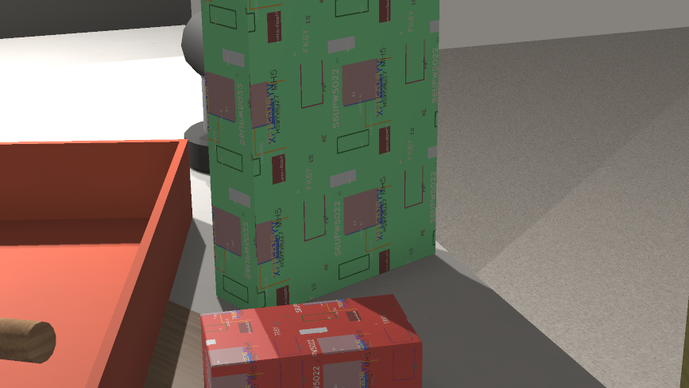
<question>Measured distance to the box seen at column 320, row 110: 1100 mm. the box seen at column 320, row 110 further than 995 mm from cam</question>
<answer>Yes.</answer>
